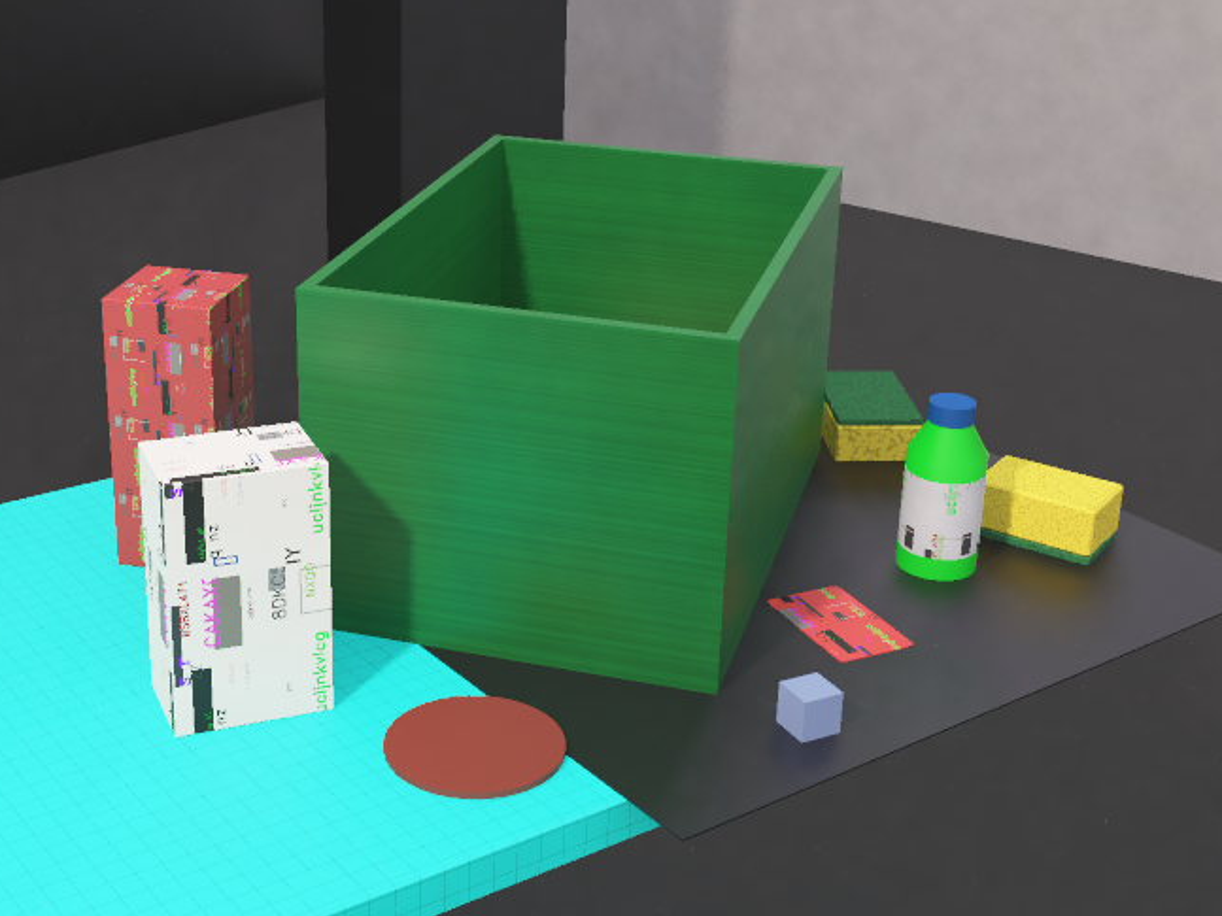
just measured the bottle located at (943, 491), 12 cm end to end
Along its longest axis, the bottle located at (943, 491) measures 12 cm.
